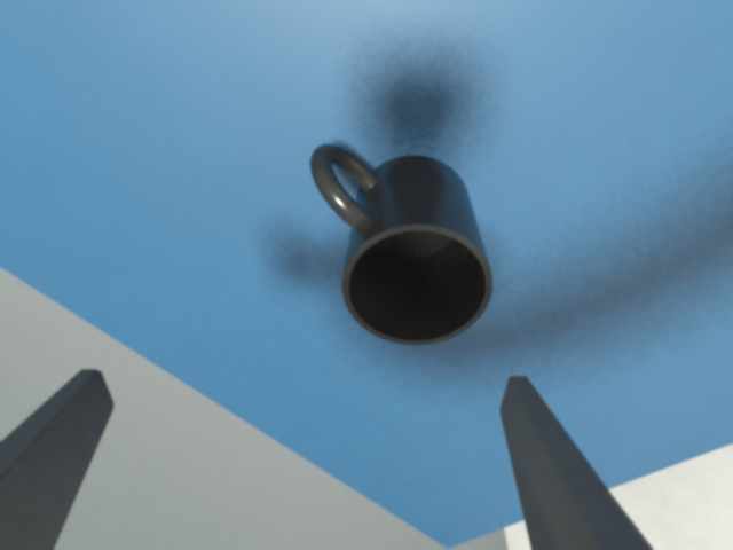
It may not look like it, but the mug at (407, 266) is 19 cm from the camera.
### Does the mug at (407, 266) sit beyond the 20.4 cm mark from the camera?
No.

